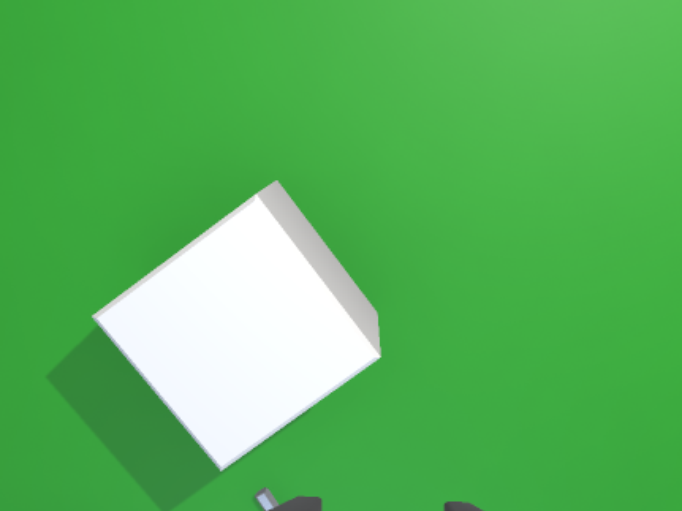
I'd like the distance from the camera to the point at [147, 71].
Around 29.8 cm

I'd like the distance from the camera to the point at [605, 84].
Around 29.4 cm

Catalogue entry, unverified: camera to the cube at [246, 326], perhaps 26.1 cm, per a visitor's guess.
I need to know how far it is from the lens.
Around 24.8 cm

